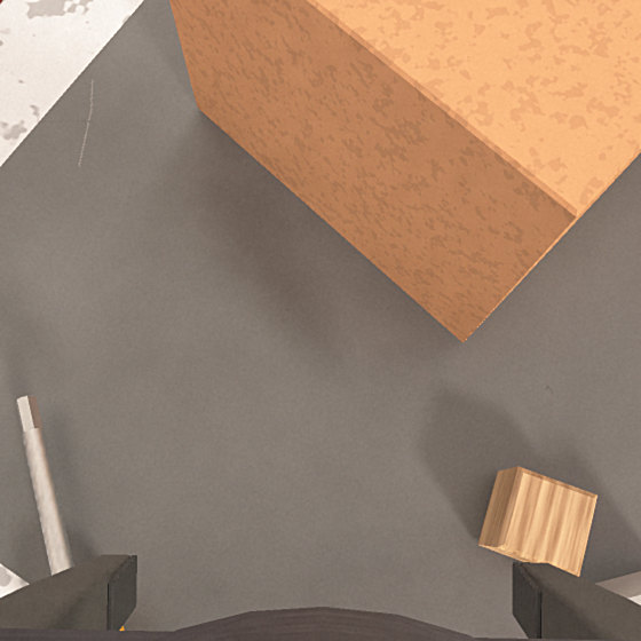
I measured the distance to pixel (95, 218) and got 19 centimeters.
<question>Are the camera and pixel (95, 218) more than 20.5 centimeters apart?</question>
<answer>No.</answer>
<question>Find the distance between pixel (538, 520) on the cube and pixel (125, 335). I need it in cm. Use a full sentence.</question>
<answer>Measured in 3D, the distance from pixel (538, 520) on the cube to pixel (125, 335) is 11.7 centimeters.</answer>
